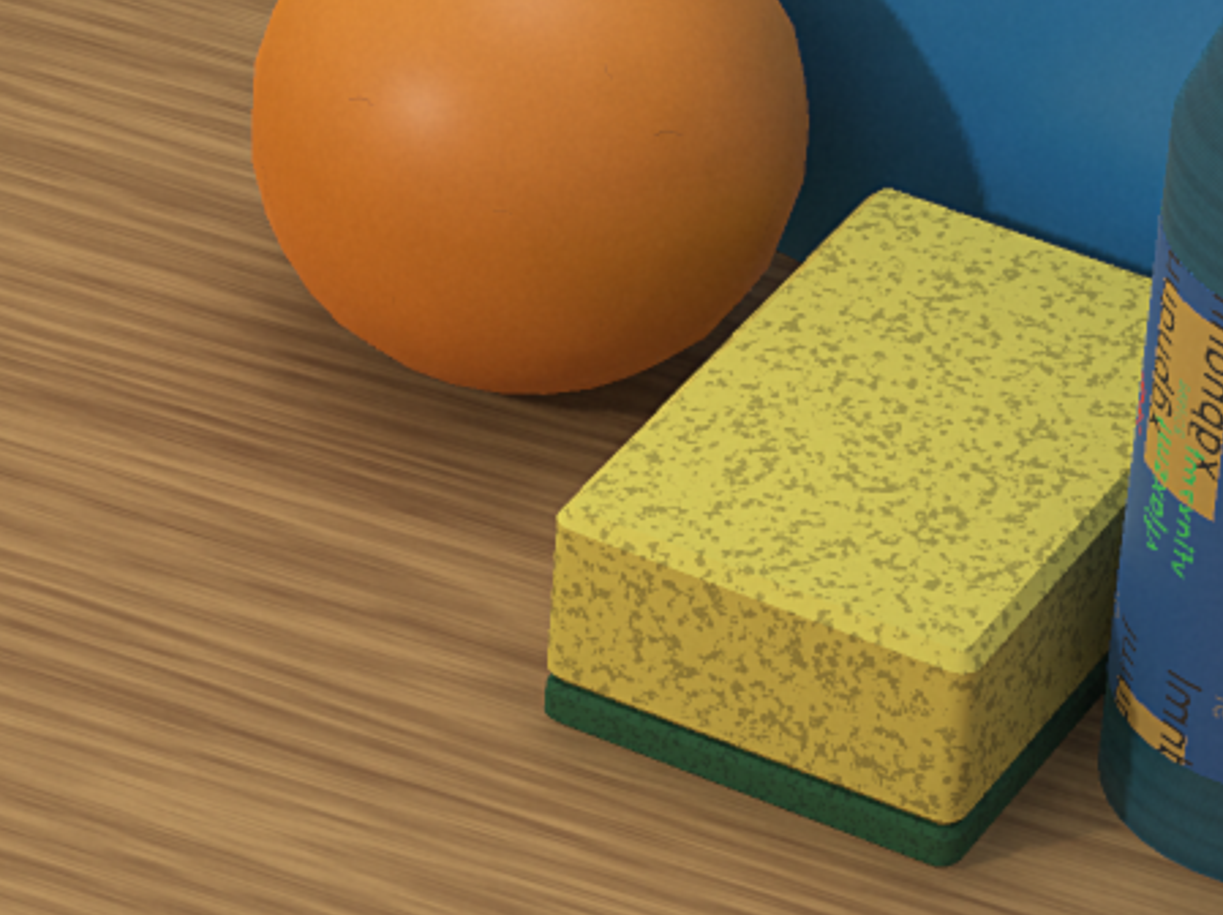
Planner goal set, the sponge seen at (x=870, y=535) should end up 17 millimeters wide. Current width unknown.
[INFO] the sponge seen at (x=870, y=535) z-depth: 1038 millimeters
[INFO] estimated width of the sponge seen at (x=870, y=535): 64 millimeters
